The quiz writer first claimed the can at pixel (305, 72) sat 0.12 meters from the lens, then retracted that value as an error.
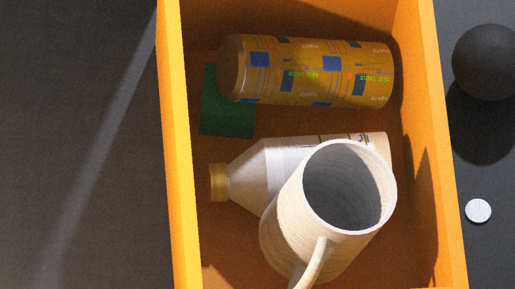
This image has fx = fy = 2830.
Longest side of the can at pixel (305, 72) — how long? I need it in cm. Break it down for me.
Depth ≈ 220.7 cm
Edges: (216, 66), (395, 77)
Apparent size = √((395 − 216)² + (77 − 66)²) = 179 px
Physical size = depth × apparent size ÷ focal length = 220.7 × 179 ÷ 2830 = 14.0 cm
